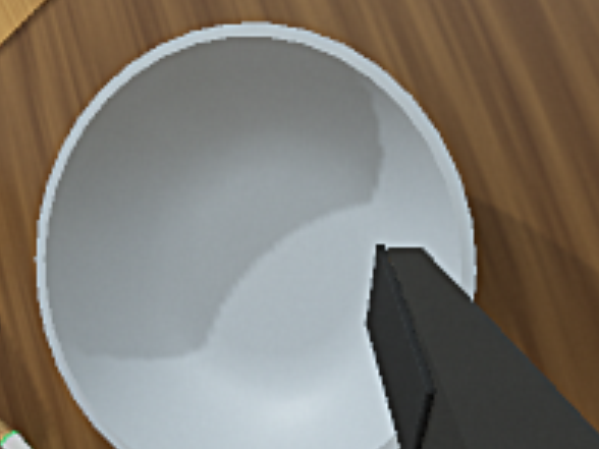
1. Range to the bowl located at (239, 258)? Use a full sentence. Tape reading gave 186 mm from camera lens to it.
The camera is separated from the bowl located at (239, 258) by 186 mm.
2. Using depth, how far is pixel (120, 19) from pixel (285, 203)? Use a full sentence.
The distance from pixel (120, 19) to pixel (285, 203) is 65 mm.
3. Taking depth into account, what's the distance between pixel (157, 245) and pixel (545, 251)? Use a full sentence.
The Euclidean distance from pixel (157, 245) to pixel (545, 251) measures 86 mm.
